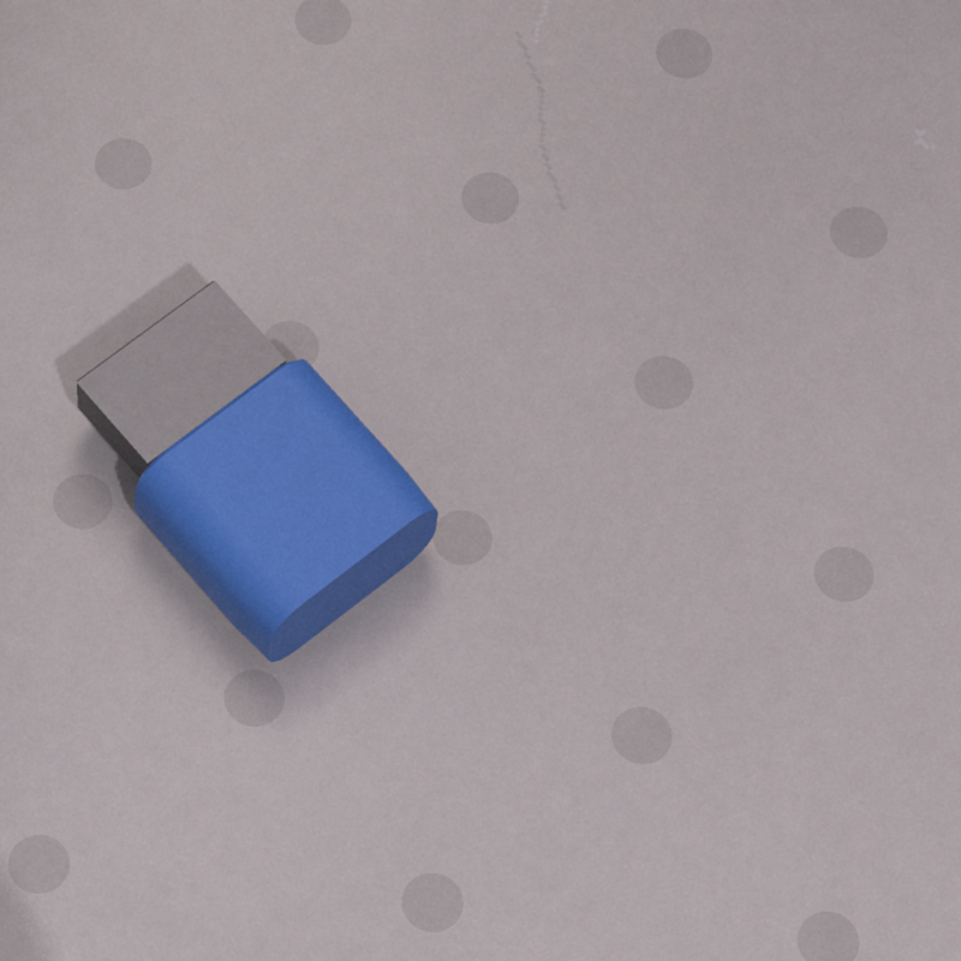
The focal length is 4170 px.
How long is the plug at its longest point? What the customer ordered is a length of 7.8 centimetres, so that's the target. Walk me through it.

Distance ≈ 49.7 cm
Edges: (135, 337), (363, 597)
Apparent span = √((363 - 135)² + (597 - 337)²) = 346 px
Physical span = distance · apparent span / focal length = 49.7 · 346 / 4170 = 4.1 cm
